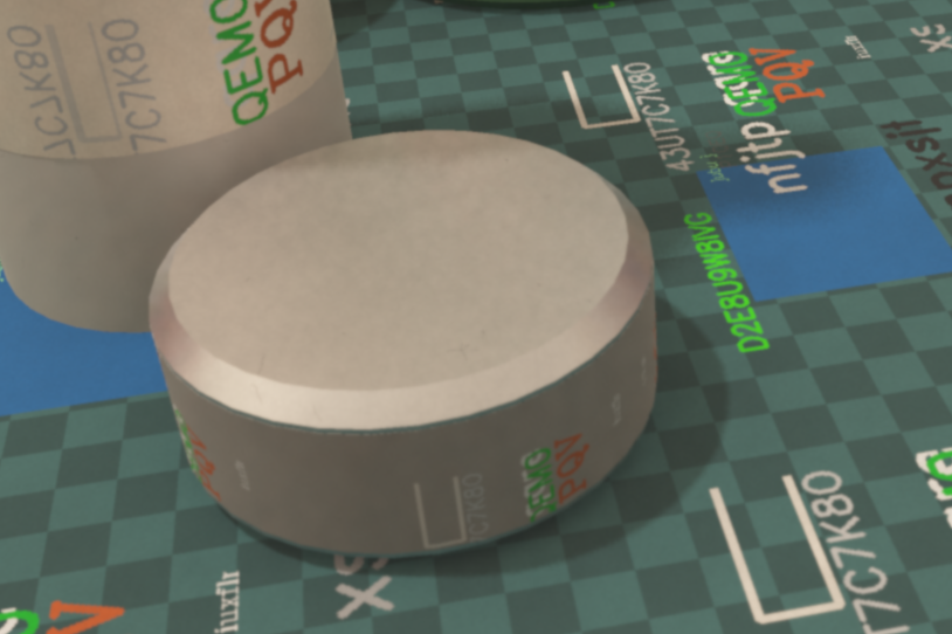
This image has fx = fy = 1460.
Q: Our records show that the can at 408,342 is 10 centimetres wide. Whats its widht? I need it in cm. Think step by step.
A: Physical size ≈ 10.0 cm (your figure)
So the width is 10.0 cm.
